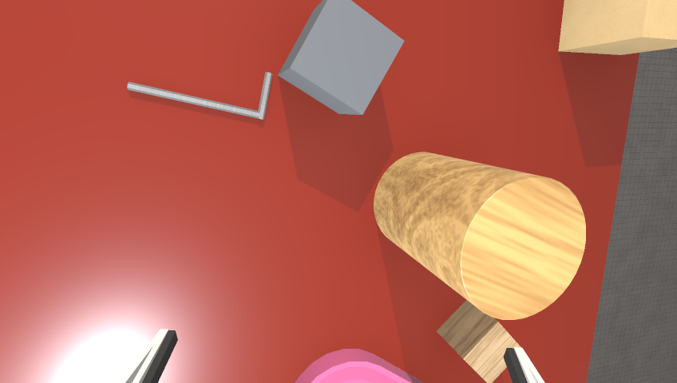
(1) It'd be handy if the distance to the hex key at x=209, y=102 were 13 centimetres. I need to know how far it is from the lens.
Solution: Roughly 18.8 centimetres from the viewpoint.
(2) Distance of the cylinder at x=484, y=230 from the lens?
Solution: About 14.4 centimetres from the camera.
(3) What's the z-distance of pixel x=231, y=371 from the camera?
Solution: About 22.2 centimetres from the camera.
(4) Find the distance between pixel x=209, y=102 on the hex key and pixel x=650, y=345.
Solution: Just about 164.6 centimetres.
